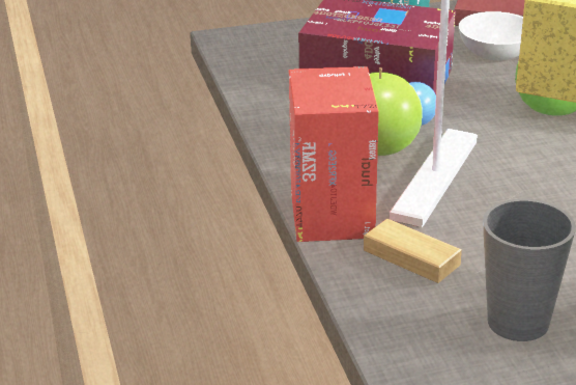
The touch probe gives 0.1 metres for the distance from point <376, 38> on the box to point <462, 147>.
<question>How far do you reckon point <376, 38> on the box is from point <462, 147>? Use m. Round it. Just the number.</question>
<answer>0.1</answer>
